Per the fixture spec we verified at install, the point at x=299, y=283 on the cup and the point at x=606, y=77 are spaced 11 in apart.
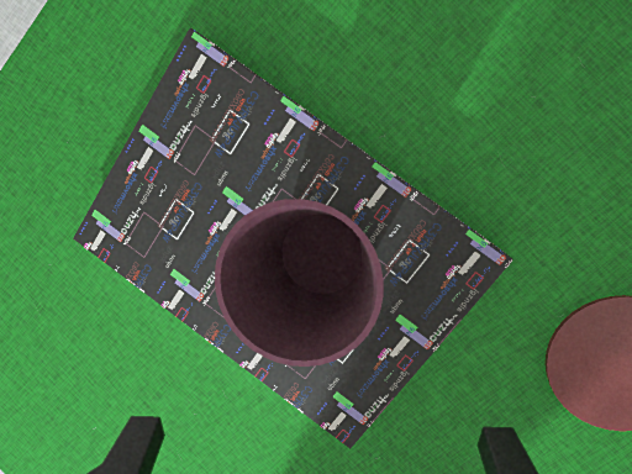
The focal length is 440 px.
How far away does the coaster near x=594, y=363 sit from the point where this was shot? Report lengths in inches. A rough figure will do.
The camera sees the coaster near x=594, y=363 at a depth of 14 in.
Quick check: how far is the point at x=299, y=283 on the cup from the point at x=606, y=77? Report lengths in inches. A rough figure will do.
Measured point to point, the point at x=299, y=283 on the cup and the point at x=606, y=77 are 11 in apart.
